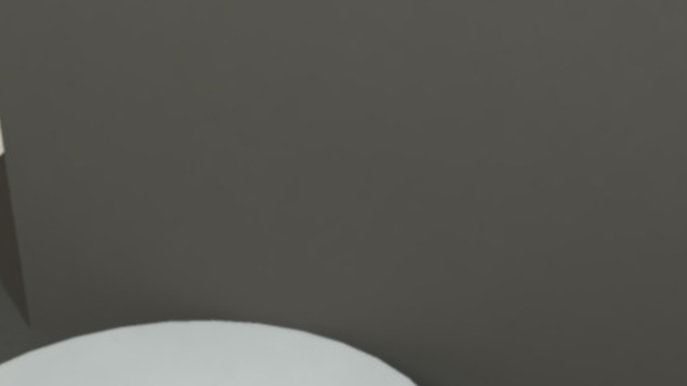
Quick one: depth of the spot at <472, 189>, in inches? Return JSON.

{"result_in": 28.7}

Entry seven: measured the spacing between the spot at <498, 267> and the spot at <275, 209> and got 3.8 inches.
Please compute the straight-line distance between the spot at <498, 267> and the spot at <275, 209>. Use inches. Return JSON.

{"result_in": 3.8}

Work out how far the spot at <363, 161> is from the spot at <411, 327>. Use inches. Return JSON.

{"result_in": 3.1}

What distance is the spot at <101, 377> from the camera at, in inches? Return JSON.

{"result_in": 32}

